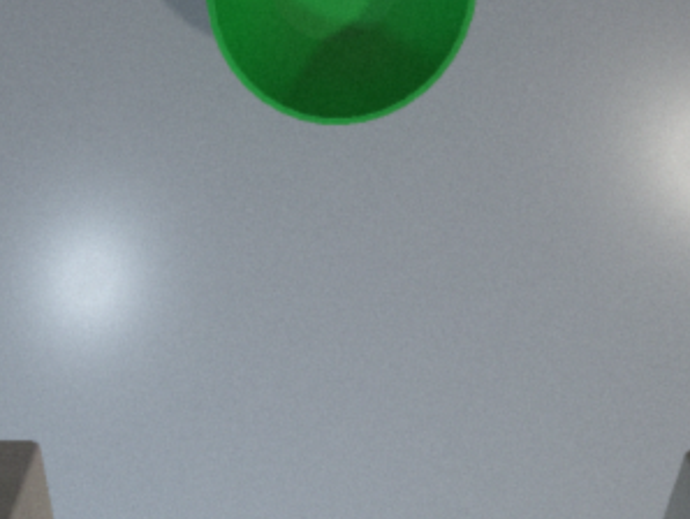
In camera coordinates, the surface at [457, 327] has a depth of 19.8 inches.
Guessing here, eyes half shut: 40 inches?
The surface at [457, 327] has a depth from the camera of 19.8 inches.
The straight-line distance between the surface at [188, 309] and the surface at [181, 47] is 5.5 inches.
